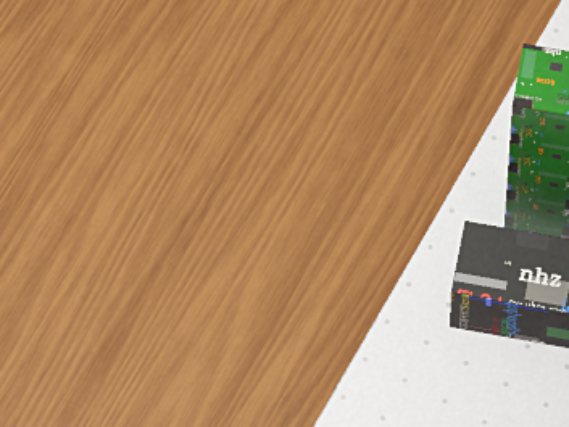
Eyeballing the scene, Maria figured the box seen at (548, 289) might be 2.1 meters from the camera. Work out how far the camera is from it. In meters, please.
3.2 meters.

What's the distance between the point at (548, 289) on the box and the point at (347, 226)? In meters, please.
1.1 meters.

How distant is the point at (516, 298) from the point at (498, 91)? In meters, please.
1.1 meters.

